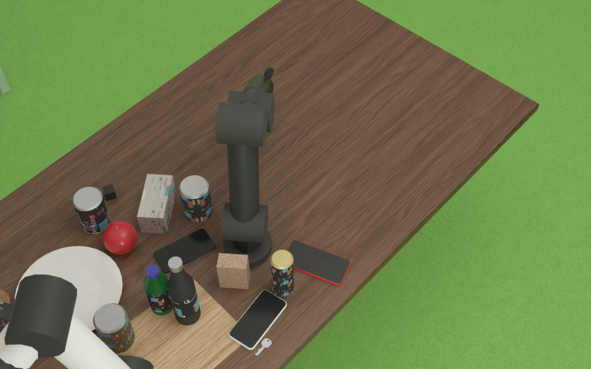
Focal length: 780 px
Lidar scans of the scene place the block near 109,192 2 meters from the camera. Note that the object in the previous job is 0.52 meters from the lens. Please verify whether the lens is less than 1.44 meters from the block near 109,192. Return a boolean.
false
